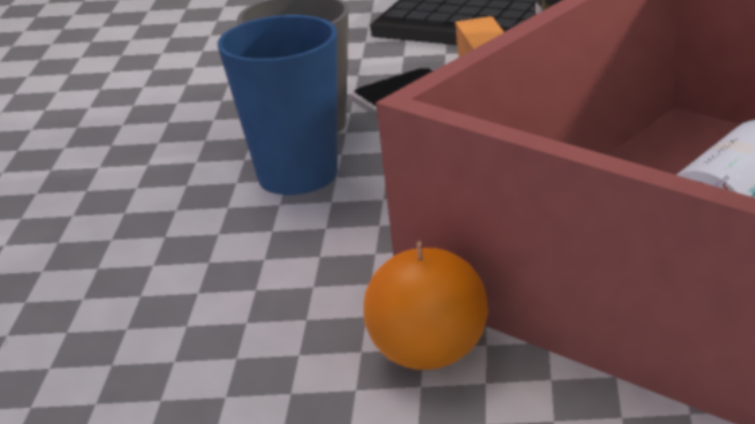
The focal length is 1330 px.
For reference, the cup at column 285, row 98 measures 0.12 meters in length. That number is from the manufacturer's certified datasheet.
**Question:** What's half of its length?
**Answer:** That comes to 0.06 meters.

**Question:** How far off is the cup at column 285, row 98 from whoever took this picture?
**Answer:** That's 0.846 meters.

